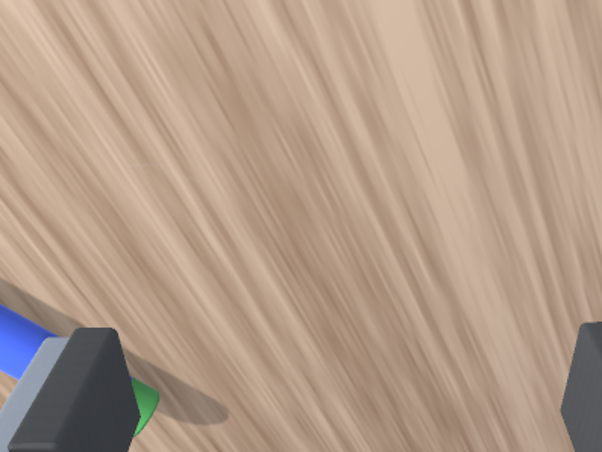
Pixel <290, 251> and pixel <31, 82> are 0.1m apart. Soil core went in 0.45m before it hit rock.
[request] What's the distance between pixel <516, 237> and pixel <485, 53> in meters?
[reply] approximately 0.068m
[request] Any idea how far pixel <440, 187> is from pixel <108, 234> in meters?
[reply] approximately 0.12m
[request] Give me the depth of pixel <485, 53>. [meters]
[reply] approximately 0.182m
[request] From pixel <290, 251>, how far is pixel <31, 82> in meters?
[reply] 0.1m
